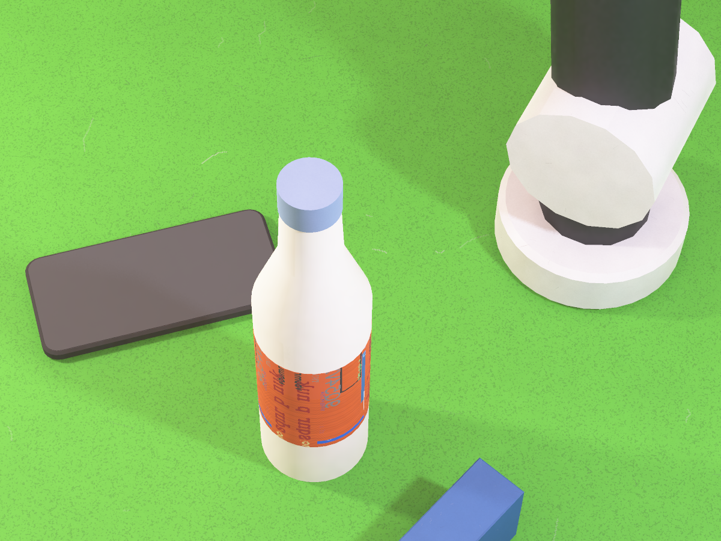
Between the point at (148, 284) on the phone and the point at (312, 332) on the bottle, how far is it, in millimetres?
211 millimetres
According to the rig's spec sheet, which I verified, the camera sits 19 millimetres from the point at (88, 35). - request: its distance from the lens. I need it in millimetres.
I think there's been a mix-up: it looks like 1131 millimetres, not 19 millimetres.
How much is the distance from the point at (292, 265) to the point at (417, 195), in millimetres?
268 millimetres
